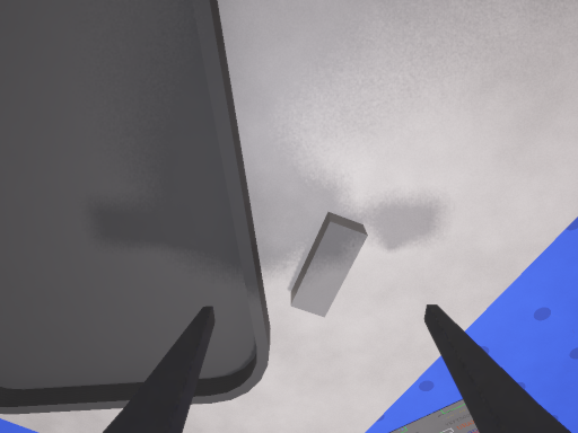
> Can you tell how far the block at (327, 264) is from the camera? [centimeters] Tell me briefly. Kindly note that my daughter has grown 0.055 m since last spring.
Somewhere near 18.7cm.
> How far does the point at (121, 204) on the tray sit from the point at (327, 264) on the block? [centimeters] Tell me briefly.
11.9cm
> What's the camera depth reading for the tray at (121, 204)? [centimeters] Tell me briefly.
18.9cm or so.
